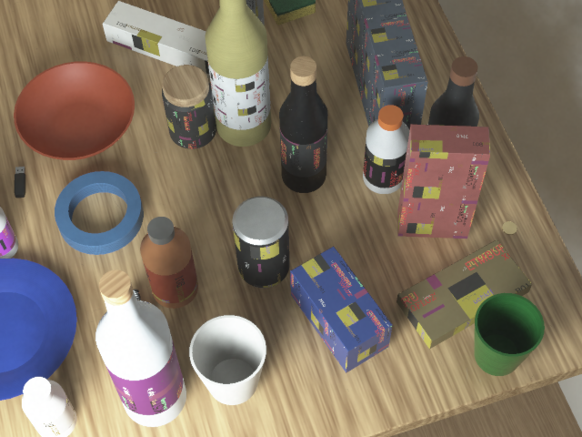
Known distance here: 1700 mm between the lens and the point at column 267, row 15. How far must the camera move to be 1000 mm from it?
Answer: 700 mm
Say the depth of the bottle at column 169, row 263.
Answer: 1337 mm
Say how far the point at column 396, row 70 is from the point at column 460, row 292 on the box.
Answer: 313 mm
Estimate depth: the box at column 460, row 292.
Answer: 1419 mm
